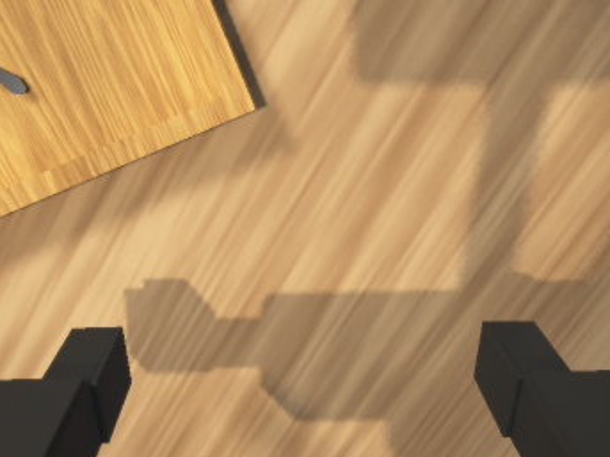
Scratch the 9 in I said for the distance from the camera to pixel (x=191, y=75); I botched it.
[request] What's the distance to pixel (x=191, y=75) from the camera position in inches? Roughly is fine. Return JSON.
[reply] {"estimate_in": 7}
